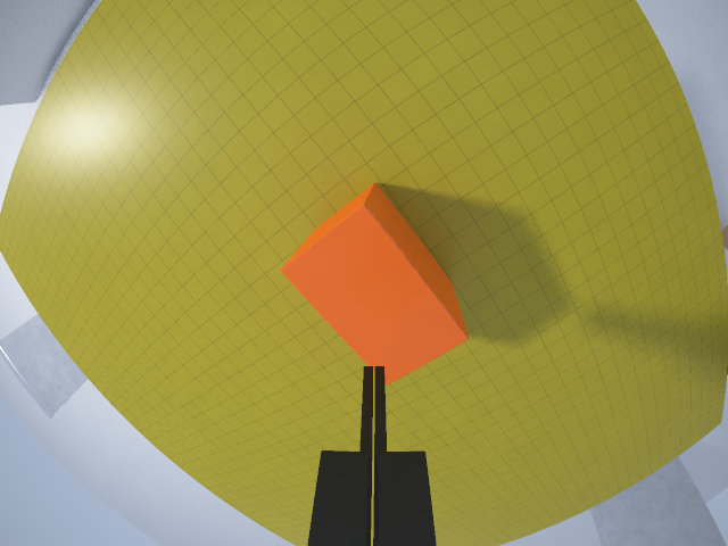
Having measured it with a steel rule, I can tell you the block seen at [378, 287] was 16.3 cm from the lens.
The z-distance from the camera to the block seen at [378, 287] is 16.3 cm.
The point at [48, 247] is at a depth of 26.4 cm.
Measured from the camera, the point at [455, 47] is 17.5 cm away.
